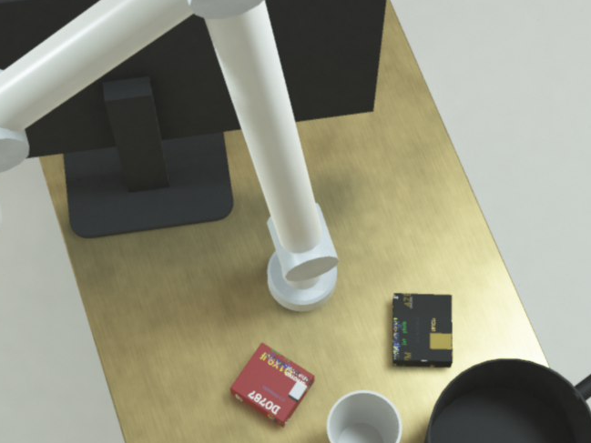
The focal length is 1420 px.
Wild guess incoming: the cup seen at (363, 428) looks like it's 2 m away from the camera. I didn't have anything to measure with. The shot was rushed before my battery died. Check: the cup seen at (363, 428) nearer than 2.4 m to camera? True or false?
true
